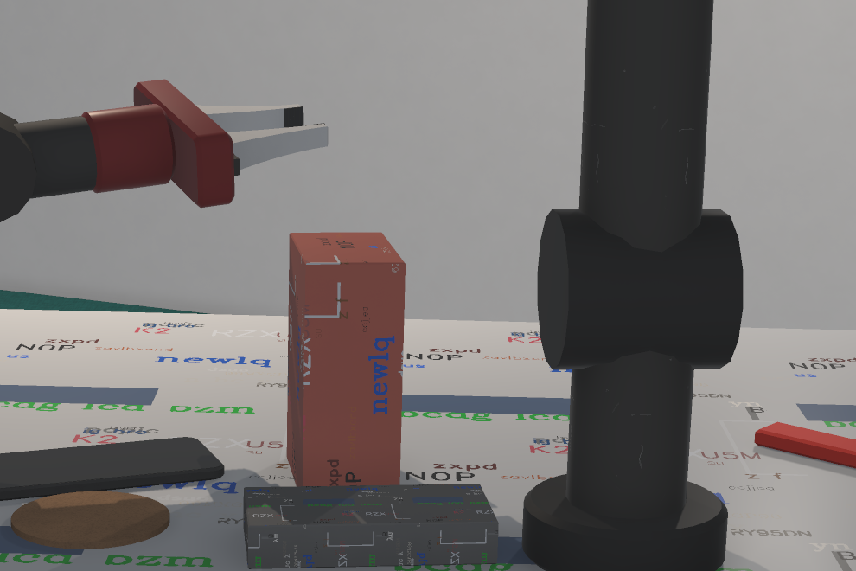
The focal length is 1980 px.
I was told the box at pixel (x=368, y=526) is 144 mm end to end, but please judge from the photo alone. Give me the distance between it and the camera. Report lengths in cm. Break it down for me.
Actual span ~ 14.7 cm
Edges: (244, 528), (498, 523)
Span in pixels = sqrt((498 - 244)**2 + (528 - 523)**2) = 254 px
Distance = focal length * actual span / span in pixels = 1980 * 14.7 / 254 = 114.6 cm
